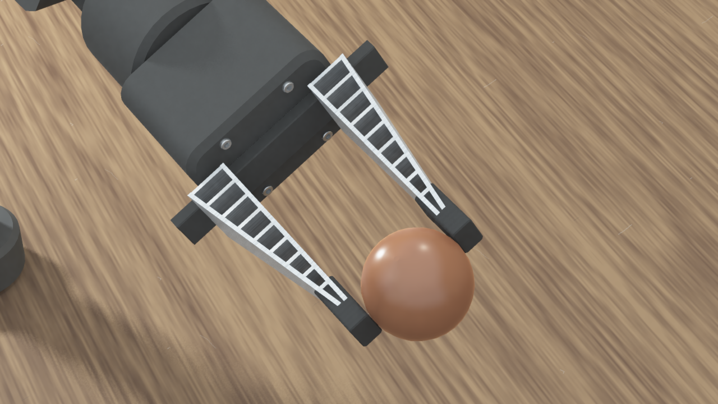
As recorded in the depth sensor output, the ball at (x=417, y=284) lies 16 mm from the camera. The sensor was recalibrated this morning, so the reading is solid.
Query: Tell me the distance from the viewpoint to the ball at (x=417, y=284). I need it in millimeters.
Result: It looks closer to 637 mm, so I'd double-check that 16 mm.
